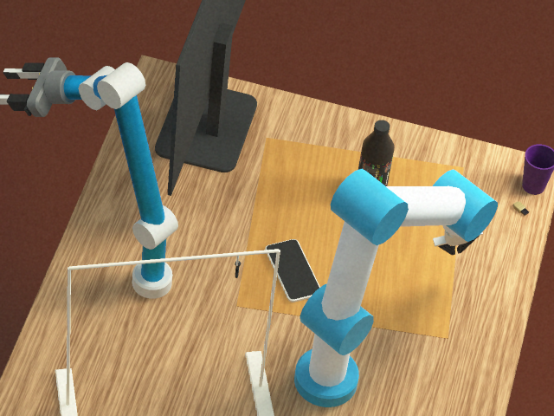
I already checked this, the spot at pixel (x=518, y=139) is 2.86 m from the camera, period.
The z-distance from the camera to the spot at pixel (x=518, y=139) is 2.86 m.
